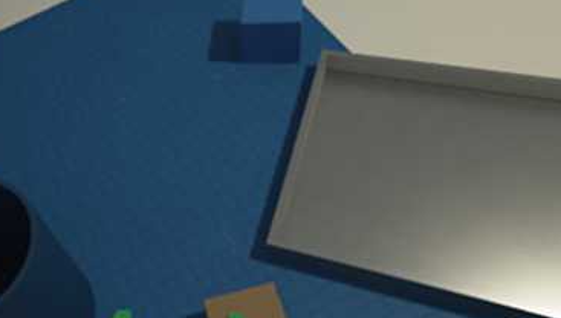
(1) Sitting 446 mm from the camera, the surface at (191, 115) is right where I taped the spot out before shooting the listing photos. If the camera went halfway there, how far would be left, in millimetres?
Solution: 223 mm
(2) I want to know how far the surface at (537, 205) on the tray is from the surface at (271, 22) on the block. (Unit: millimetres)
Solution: Approximately 214 mm
